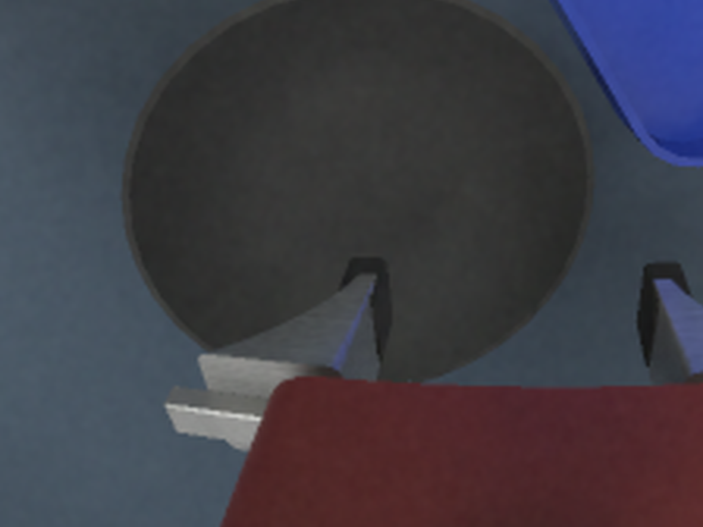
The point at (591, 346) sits 35.4 centimetres from the camera.
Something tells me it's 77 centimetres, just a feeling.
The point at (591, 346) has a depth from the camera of 35.4 centimetres.
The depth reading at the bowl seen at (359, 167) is 27.3 centimetres.
